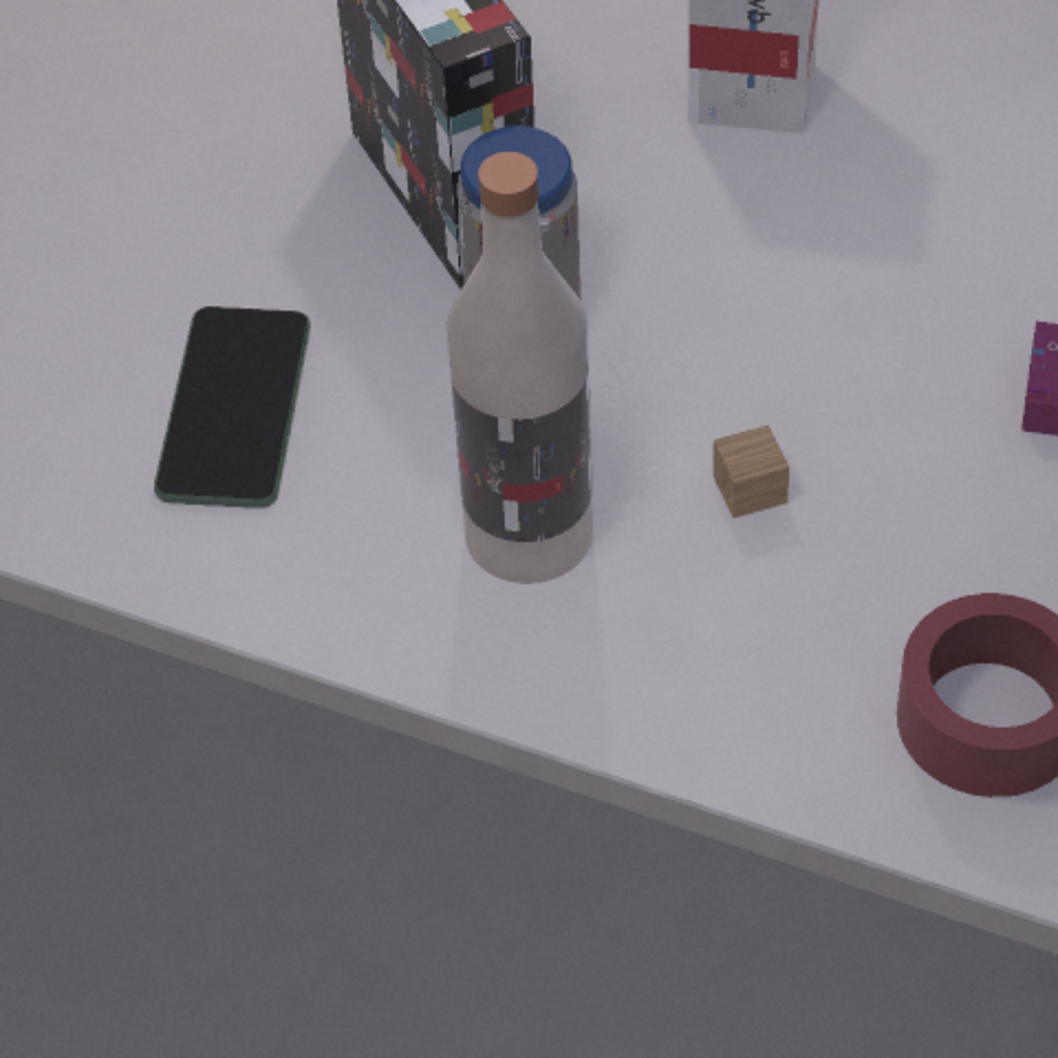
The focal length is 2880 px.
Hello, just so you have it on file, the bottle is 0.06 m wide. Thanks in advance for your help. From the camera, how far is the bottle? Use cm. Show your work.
Actual span ≈ 6.0 cm (from the question)
Endpoints: (451, 370), (588, 365)
Span in the image = √((588 - 451)² + (370 - 365)²) = 137 px
Distance = focal length · actual span / span in the image = 2880 · 6.0 / 137 = 126.1 cm
